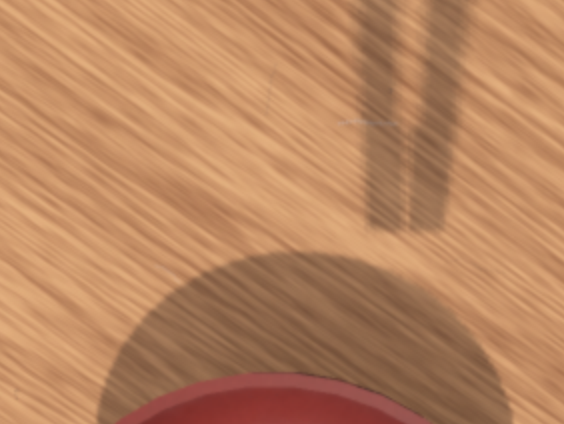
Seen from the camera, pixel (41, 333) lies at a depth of 0.163 metres.
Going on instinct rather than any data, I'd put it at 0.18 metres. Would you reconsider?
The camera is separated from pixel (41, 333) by 0.163 metres.
